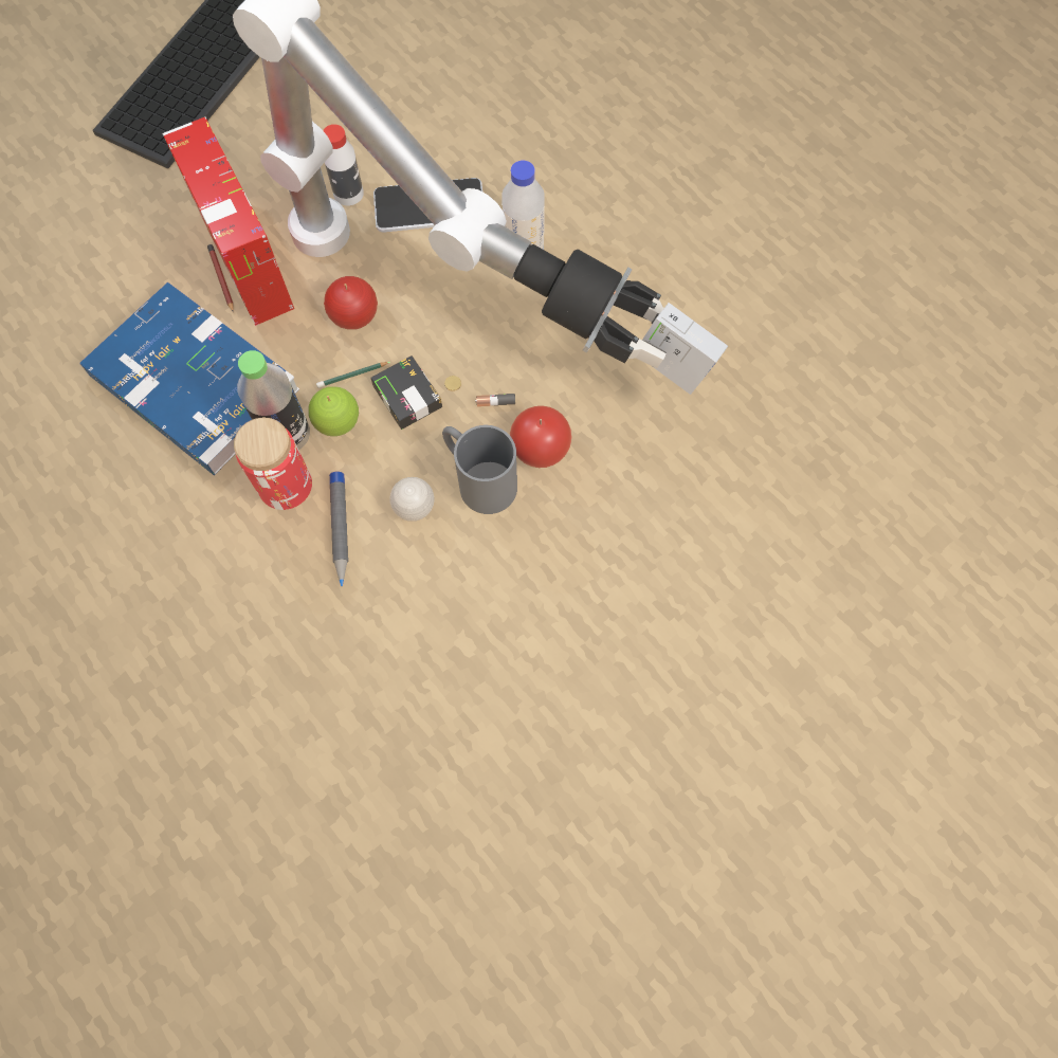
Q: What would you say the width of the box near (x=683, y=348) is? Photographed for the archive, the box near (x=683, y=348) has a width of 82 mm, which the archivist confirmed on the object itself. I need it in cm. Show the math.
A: Actual span ≈ 8.2 cm (from the question)
No estimate is needed, so the answer is 8.2 cm.
